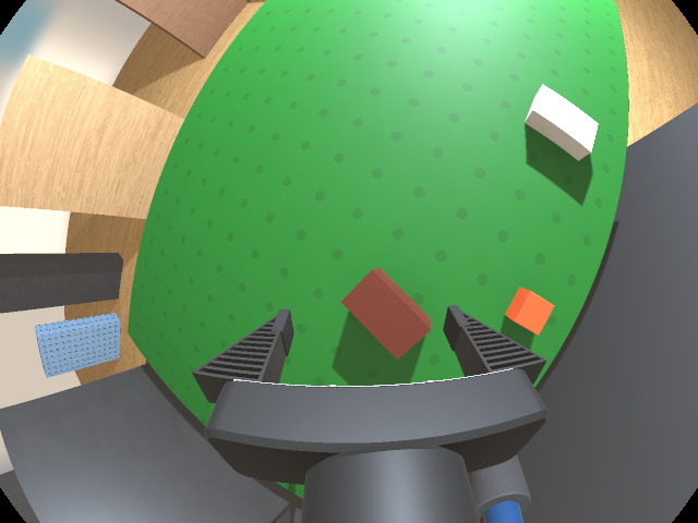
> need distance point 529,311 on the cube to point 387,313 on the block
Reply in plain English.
Just about 130mm.
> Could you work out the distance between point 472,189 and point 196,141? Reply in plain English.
403mm
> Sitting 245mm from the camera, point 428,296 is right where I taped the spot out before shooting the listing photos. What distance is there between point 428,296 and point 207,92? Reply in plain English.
Straight line: 470mm.
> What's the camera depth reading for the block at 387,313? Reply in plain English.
216mm from the camera.
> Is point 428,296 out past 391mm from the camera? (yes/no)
No
